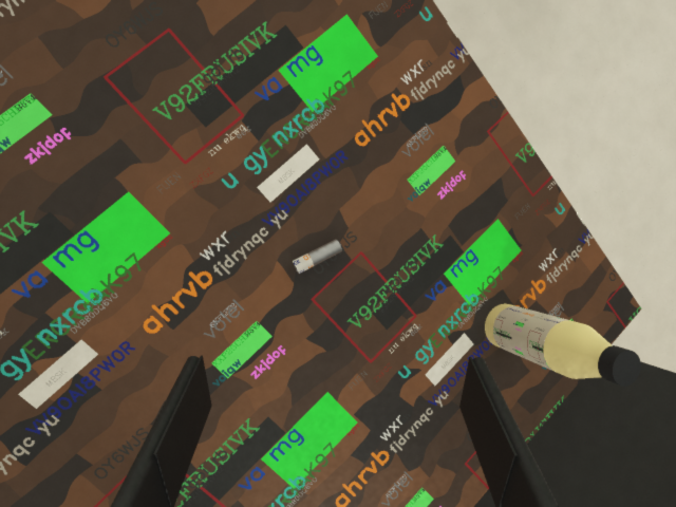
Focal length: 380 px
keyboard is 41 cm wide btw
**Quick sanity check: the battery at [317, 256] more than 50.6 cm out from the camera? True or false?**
false

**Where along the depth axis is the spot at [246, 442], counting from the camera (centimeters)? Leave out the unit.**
38.4

